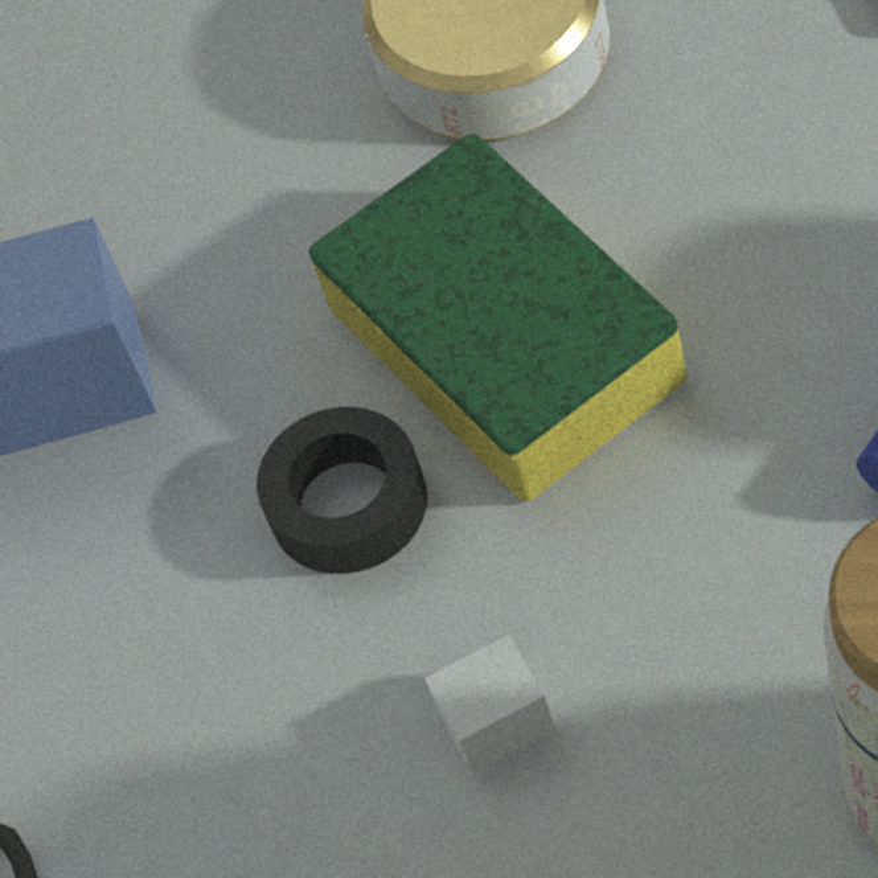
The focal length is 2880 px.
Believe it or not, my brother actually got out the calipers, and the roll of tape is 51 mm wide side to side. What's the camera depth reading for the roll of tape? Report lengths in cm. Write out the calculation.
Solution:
True size = 5.1 cm, as given
Endpoints: (268, 522), (417, 458)
Apparent size = √((417 - 268)² + (522 - 458)²) = 162 px
Distance from the camera = focal length · true size / apparent size = 2880 · 5.1 / 162 = 90.7 cm
